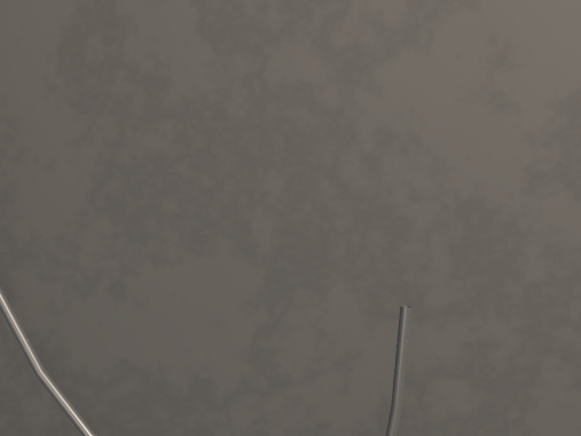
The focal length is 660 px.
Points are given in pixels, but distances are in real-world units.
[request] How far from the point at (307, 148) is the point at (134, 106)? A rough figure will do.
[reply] 8 cm
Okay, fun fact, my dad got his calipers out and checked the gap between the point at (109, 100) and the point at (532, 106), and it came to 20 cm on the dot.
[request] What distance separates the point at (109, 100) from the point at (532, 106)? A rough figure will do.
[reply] 20 cm
